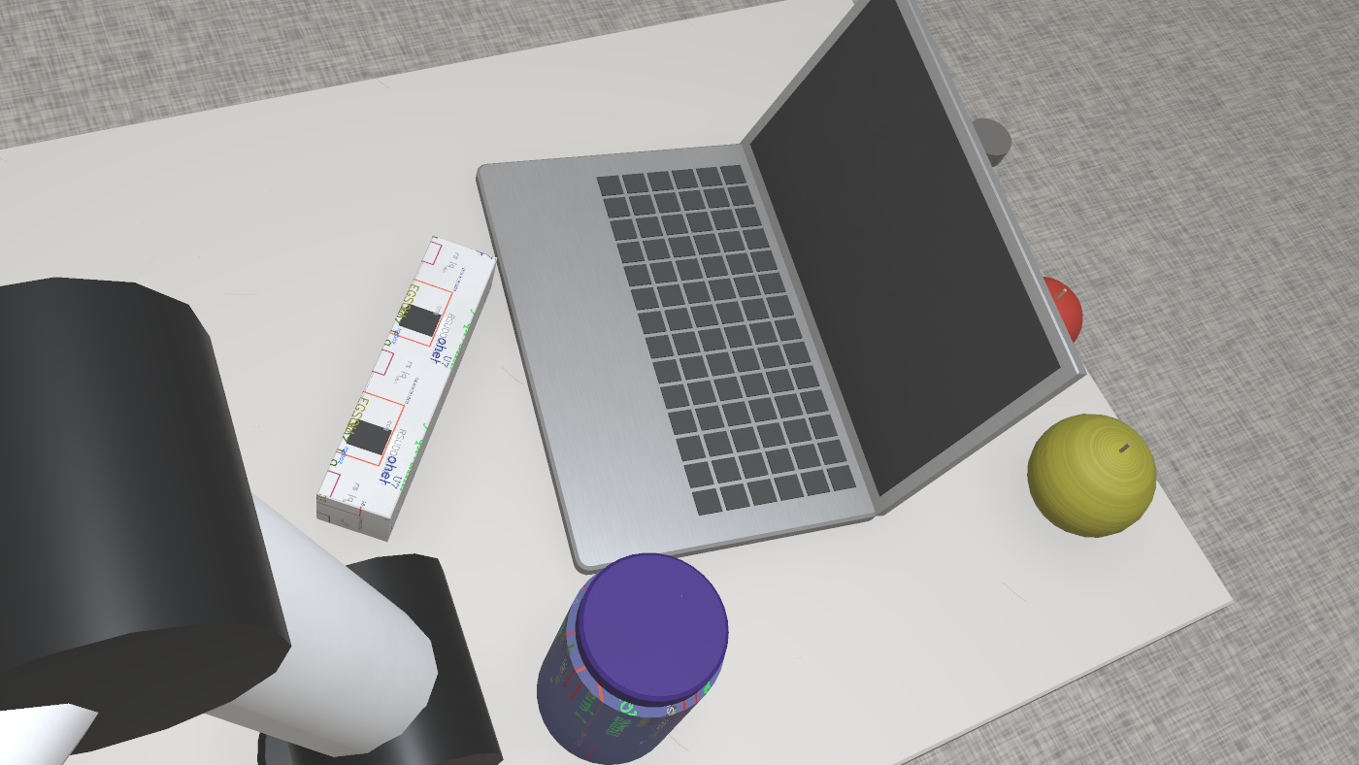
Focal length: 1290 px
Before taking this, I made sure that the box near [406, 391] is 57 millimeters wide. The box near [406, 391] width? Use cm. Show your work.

Actual size = 5.7 cm (as stated)
So the width is 5.7 cm.
